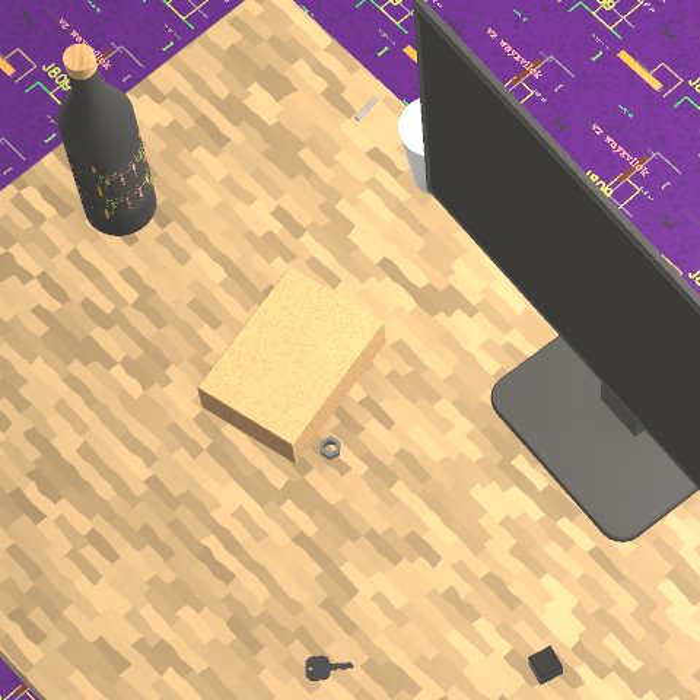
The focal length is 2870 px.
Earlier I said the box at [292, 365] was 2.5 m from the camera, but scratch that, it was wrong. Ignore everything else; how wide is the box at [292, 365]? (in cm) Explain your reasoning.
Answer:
Depth: about 290.1 cm
Edges: (242, 431), (340, 298)
Size in the image = sqrt((340 - 242)^2 + (431 - 298)^2) = 165 px
Actual size = depth * size in the image / focal length = 290.1 * 165 / 2870 = 16.7 cm
